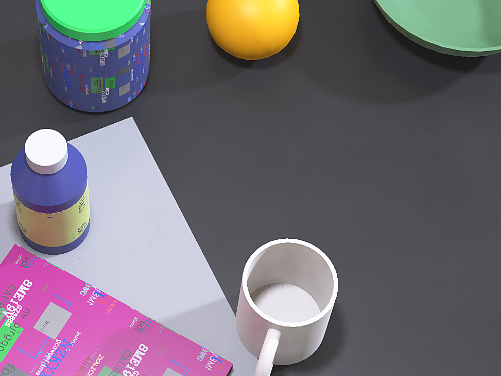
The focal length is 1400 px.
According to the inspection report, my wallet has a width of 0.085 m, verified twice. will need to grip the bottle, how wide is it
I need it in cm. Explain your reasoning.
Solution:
Depth: about 102.9 cm
Edges: (14, 197), (87, 186)
Apparent size = sqrt((87 - 14)^2 + (197 - 186)^2) = 74 px
True size = depth * apparent size / focal length = 102.9 * 74 / 1400 = 5.4 cm
